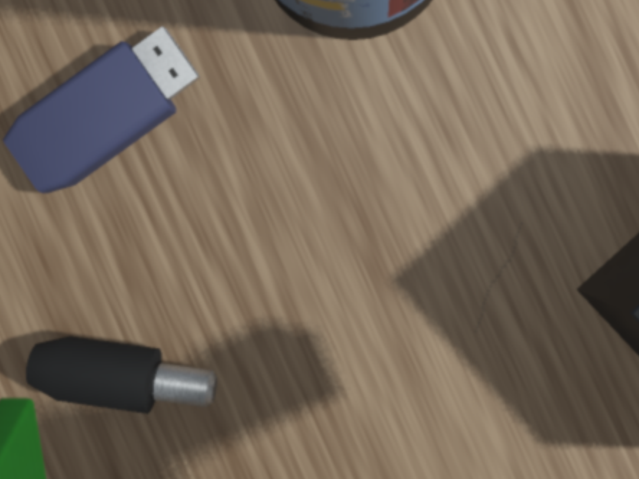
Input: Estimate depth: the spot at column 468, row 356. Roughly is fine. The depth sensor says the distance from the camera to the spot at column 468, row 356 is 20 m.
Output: 20 m can't be right. It looks like about 20 cm.
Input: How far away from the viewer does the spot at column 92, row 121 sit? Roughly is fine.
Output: 20 cm
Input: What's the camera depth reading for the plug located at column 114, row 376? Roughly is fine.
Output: 19 cm
